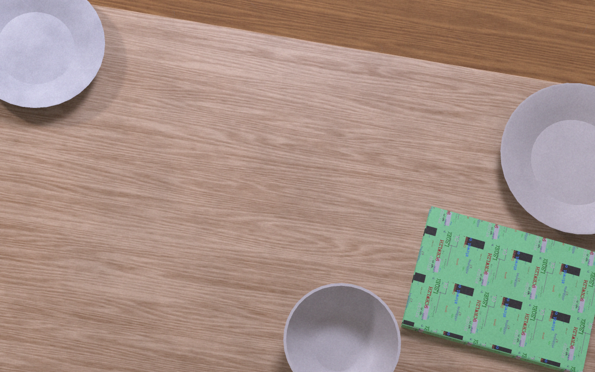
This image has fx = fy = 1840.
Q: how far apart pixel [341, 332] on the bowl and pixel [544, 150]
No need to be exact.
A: Approx. 0.3 meters
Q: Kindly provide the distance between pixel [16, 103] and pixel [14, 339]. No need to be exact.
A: Approx. 0.3 meters
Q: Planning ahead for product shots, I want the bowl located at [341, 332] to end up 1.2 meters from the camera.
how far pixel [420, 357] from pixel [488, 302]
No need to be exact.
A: Approx. 0.1 meters
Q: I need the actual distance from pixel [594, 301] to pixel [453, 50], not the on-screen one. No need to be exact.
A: Approx. 0.9 meters
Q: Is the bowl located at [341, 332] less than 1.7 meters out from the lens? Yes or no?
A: No
